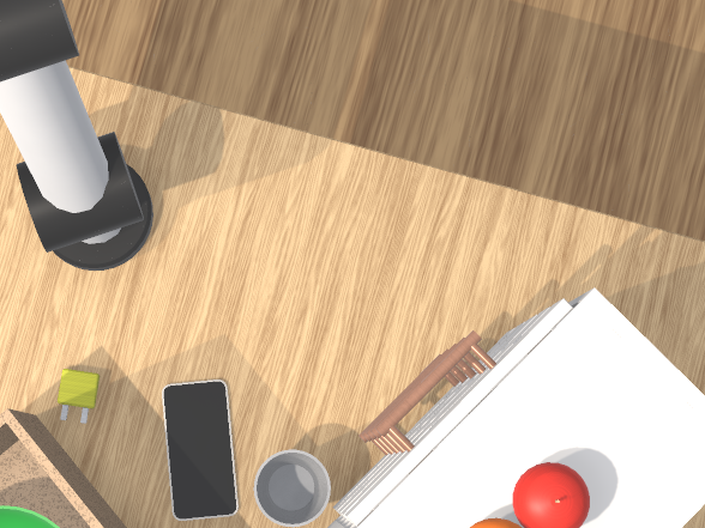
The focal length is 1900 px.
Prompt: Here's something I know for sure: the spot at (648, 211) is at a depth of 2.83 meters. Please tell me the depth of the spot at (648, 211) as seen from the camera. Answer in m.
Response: 2.83 meters

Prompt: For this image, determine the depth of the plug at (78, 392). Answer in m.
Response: 2.05 meters

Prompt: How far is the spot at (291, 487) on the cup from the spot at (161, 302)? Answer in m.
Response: 0.25 meters

